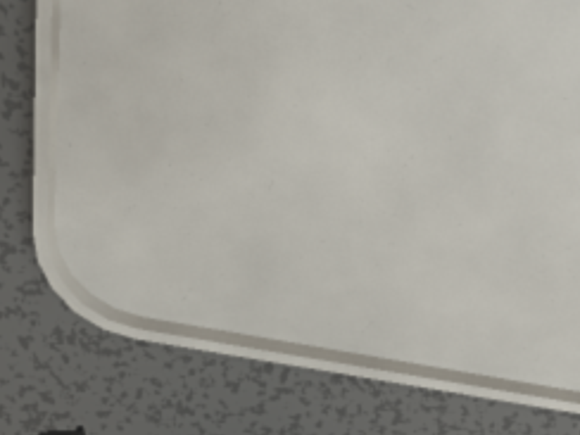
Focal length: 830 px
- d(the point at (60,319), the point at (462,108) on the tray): 6.5 in
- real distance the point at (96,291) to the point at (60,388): 2 in
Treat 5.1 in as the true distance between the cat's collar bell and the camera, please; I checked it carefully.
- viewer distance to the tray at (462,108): 10.4 in
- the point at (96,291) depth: 12 in
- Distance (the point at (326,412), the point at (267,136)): 4.6 in
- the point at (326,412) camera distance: 12.8 in
